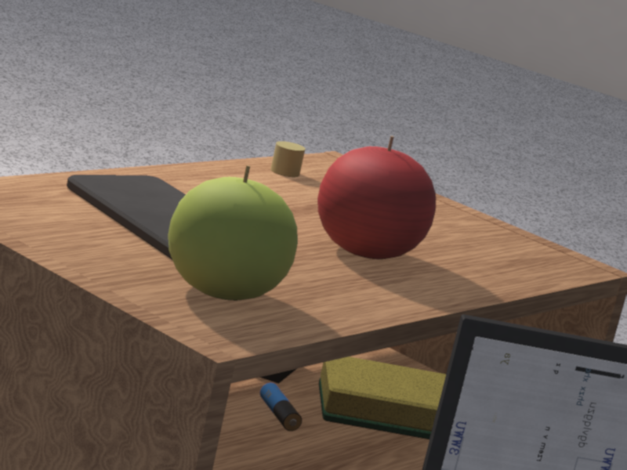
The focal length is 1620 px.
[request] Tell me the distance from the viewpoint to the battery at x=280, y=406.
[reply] 113 cm
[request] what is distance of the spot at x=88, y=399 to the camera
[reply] 92.6 cm
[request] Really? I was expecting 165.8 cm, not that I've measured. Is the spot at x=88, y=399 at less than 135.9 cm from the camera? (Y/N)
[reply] Y
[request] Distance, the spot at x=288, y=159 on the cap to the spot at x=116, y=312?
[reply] 37.1 cm
